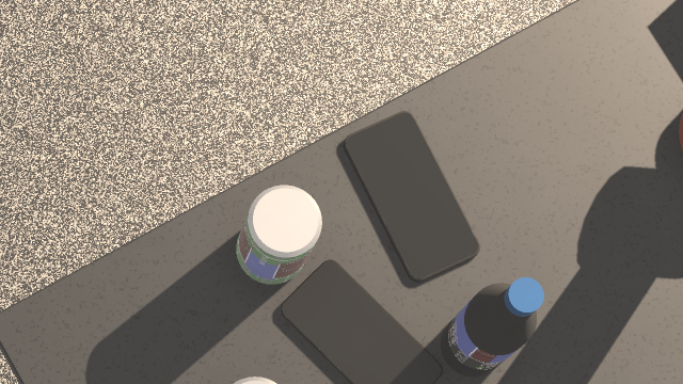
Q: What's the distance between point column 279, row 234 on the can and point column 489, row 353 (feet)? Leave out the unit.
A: 0.7
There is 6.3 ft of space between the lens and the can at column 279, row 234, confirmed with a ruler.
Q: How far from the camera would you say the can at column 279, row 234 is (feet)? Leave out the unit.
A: 6.3
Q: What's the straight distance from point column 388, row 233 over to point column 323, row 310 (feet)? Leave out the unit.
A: 0.3
